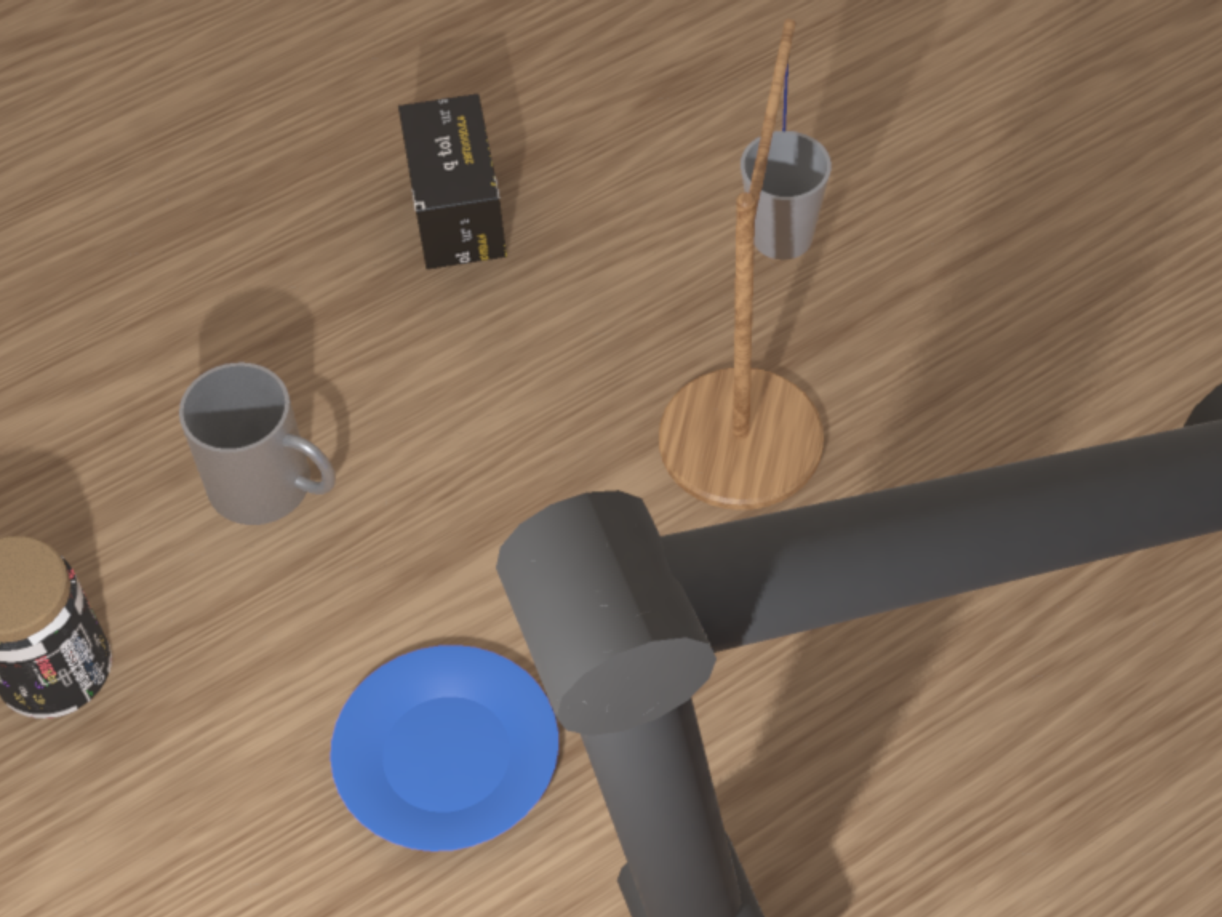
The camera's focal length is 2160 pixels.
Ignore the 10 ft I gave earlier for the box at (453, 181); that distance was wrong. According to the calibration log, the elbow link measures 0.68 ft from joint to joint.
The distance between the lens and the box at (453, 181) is 6 ft.
